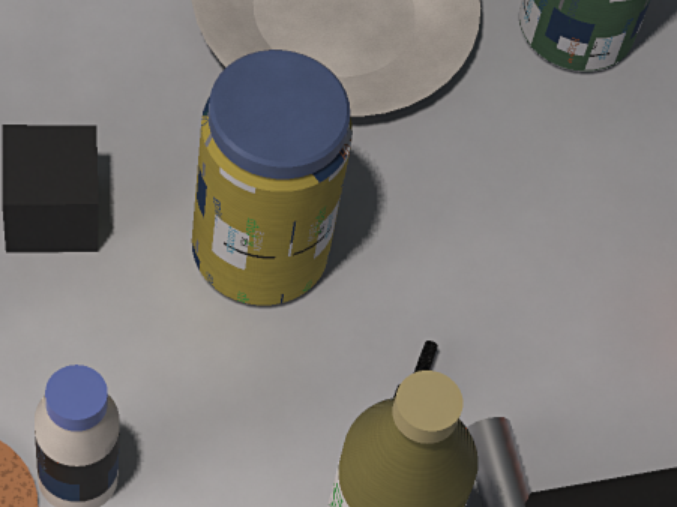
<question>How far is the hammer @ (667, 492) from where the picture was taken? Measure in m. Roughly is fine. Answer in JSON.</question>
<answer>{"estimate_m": 1.08}</answer>
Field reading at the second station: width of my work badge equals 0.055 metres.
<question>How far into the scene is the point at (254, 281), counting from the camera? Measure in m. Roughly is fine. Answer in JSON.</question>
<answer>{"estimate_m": 1.11}</answer>
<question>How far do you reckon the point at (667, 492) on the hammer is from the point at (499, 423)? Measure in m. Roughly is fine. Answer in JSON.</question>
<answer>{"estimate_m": 0.1}</answer>
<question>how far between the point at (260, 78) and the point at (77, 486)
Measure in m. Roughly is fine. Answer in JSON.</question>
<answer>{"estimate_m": 0.23}</answer>
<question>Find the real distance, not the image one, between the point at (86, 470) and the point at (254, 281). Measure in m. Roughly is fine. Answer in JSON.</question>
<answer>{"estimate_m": 0.15}</answer>
